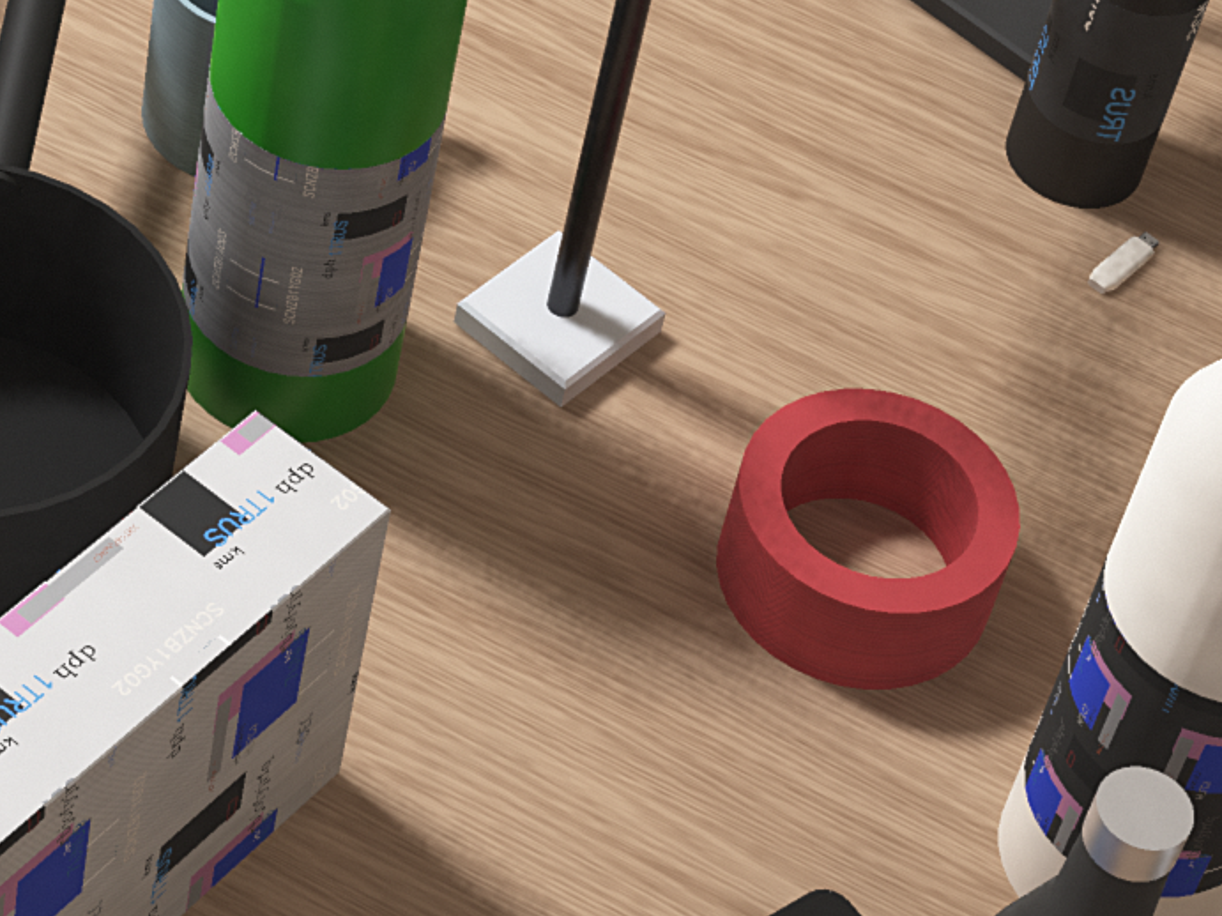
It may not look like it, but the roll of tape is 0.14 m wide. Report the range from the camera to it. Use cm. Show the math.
Actual size = 14.0 cm (given)
Endpoints: (730, 499), (1003, 579)
Size in the image = √((1003 - 730)² + (579 - 499)²) = 284 px
Focal length ≈ 4030 px
Depth = focal length × actual size / size in the image = 4030 × 14.0 / 284 = 198.7 cm
